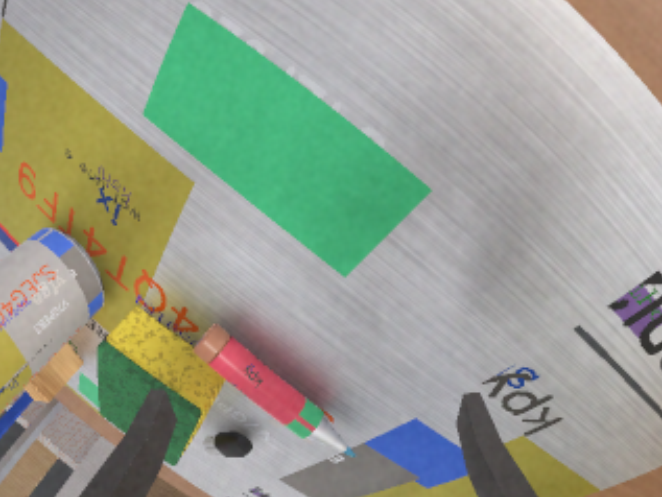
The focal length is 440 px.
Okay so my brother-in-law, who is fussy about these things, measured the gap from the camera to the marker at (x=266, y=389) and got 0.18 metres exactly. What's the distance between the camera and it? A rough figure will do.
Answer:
0.18 metres
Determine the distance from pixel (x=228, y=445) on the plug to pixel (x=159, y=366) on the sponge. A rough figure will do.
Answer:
About 0.08 metres
